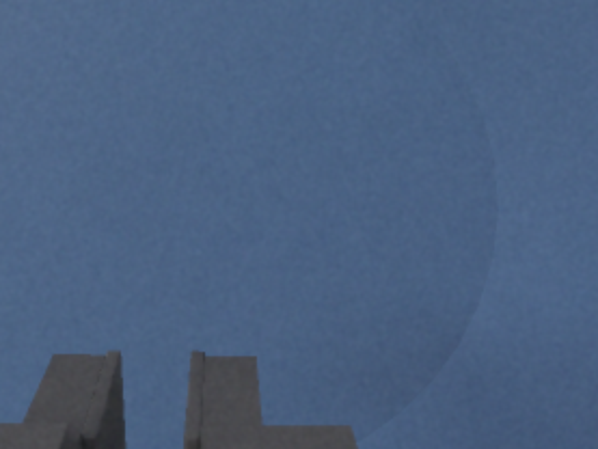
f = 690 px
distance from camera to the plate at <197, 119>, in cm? 14.6 cm.
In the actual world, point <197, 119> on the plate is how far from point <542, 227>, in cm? The distance is about 8 cm.
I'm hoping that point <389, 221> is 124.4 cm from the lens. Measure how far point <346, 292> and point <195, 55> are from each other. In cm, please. Straight line: 6.3 cm.
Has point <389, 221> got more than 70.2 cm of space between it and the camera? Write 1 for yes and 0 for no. 0
